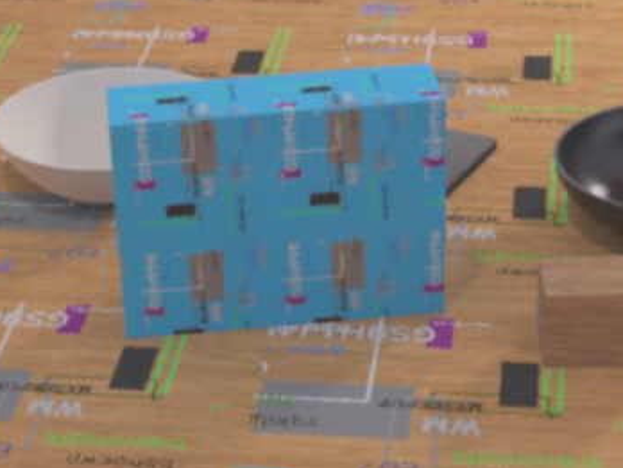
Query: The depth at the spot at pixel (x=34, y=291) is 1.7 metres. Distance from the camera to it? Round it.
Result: 1.7 metres.
